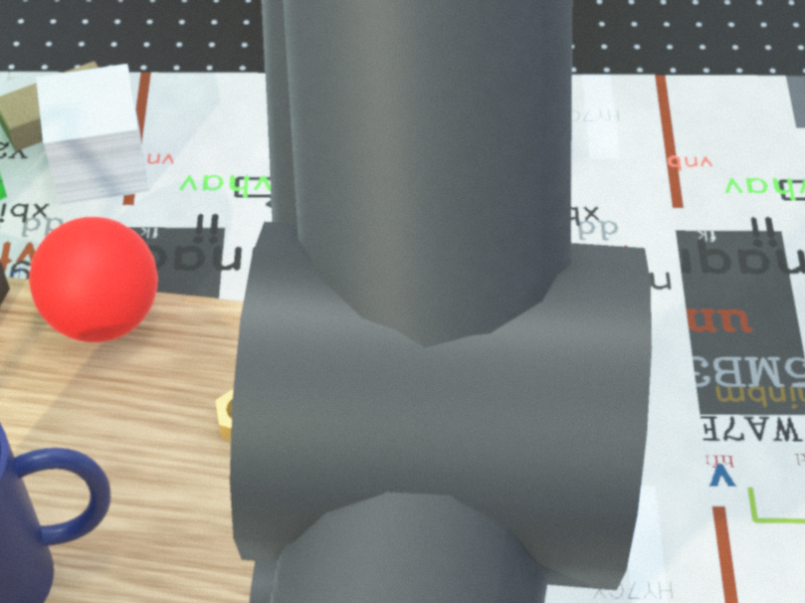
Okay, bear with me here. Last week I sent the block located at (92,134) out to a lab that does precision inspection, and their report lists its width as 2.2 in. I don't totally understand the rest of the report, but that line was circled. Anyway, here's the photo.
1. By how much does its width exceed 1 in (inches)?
1.2 in.
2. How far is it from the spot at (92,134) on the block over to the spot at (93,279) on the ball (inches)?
4.6 in.
